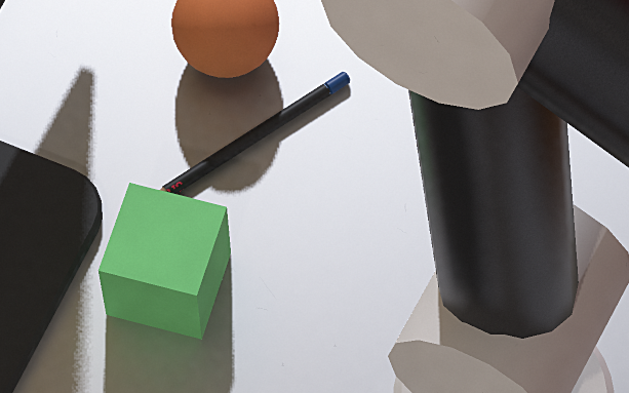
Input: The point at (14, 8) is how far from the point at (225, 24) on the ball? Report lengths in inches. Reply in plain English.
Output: I'd say 5.3 in.
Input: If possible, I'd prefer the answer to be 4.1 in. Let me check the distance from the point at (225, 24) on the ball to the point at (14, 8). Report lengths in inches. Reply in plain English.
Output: I'd say 5.3 in.
